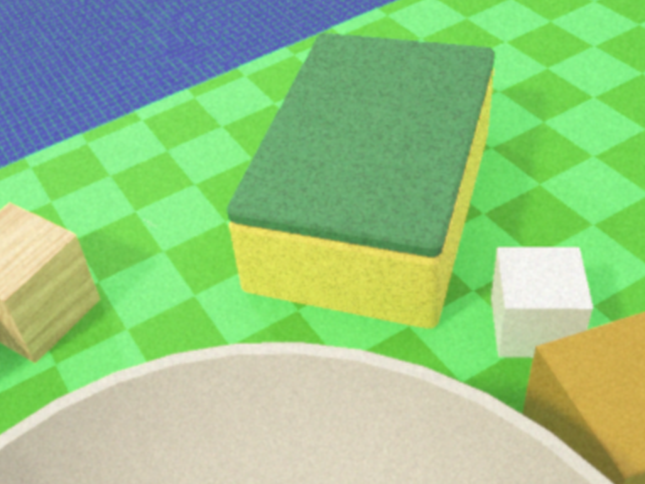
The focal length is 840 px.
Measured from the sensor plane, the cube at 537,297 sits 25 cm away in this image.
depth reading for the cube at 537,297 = 25 cm.
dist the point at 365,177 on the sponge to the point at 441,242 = 3 cm.
